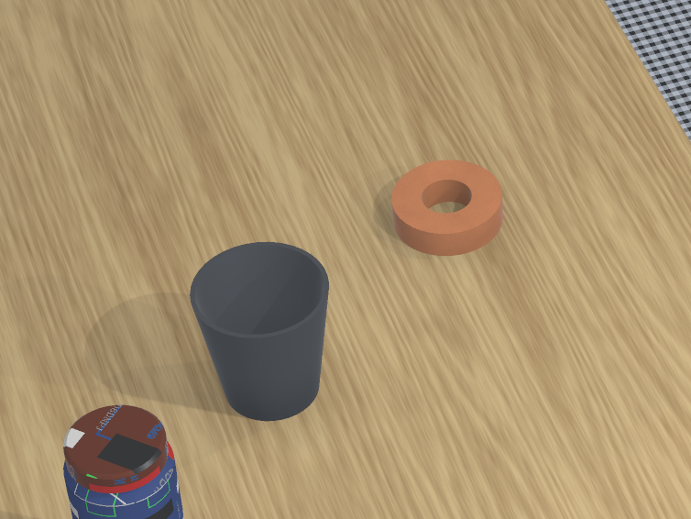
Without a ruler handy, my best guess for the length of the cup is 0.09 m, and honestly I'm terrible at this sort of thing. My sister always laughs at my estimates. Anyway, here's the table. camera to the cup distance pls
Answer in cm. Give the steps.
True size ≈ 10.6 cm
Endpoints: (259, 242), (259, 420)
Apparent size = 420 - 242 = 178 px
Focal length ≈ 3090 px
Distance = focal length · true size / apparent size = 3090 · 10.6 / 178 = 184.0 cm
